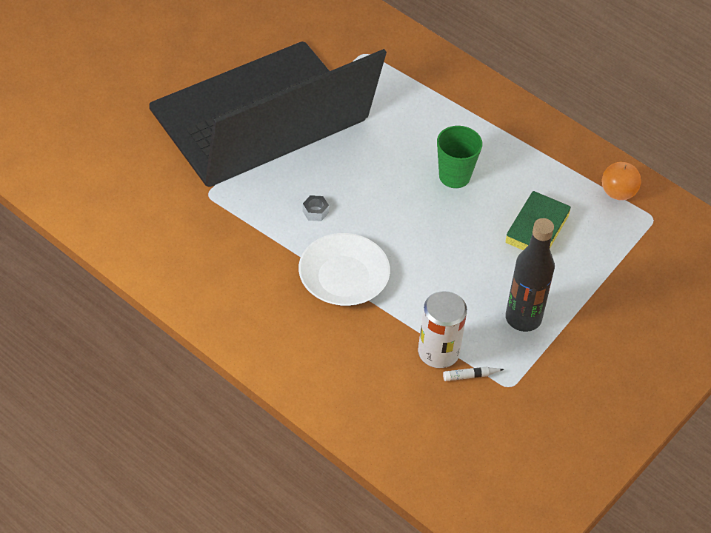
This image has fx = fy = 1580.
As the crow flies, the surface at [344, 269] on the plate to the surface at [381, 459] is 36 centimeters.
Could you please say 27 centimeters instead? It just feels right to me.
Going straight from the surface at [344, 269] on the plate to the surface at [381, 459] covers 36 centimeters.
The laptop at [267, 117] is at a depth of 257 centimeters.
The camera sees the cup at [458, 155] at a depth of 271 centimeters.
